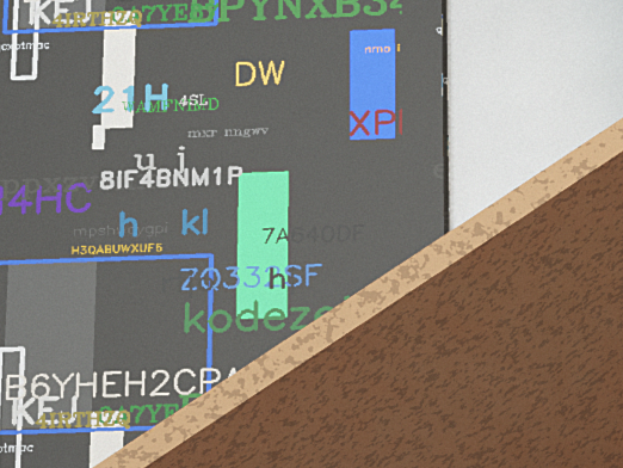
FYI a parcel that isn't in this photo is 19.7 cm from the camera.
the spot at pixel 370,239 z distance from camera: 91.1 cm
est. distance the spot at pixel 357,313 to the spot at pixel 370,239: 22.9 cm
